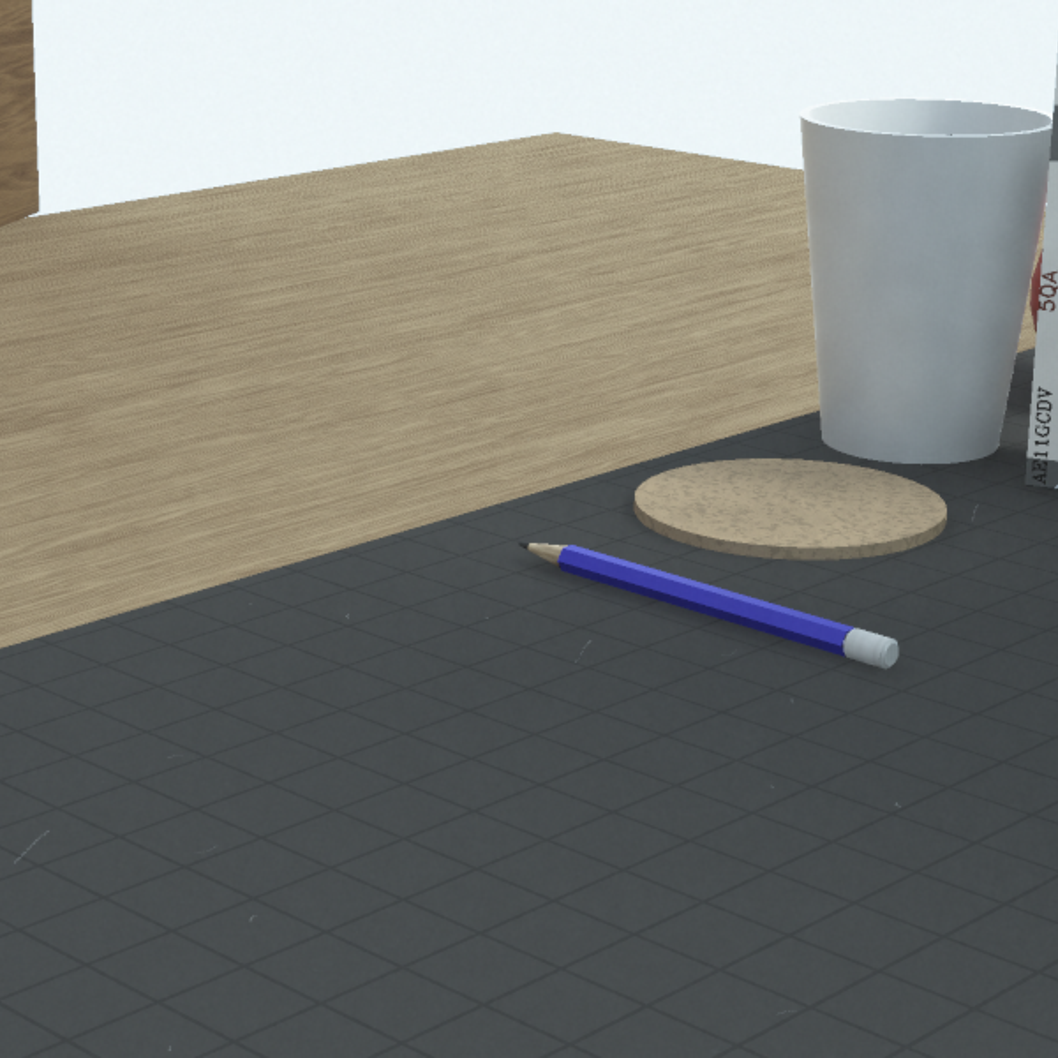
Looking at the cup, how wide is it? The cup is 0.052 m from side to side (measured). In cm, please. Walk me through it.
Actual size = 5.2 cm (from the question)
Answer: 5.2 cm
